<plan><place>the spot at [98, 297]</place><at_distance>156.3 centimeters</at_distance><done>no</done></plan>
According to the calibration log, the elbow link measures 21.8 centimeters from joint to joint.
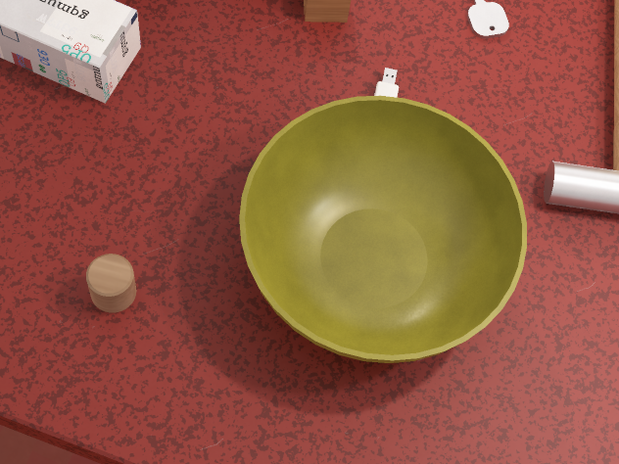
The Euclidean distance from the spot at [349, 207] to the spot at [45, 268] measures 18.1 centimeters.
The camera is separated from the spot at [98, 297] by 64.9 centimeters.
